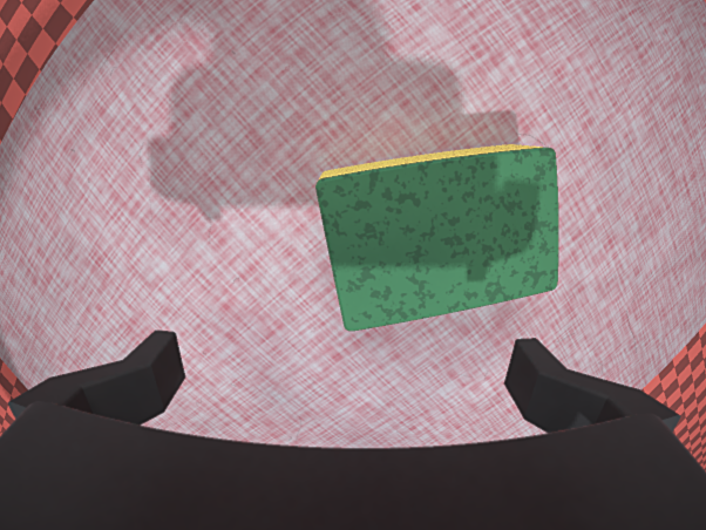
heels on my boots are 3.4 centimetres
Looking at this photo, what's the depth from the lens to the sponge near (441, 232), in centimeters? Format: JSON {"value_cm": 13.4}
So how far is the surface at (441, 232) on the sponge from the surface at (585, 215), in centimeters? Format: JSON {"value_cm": 10.5}
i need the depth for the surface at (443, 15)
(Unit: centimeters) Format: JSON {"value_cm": 14}
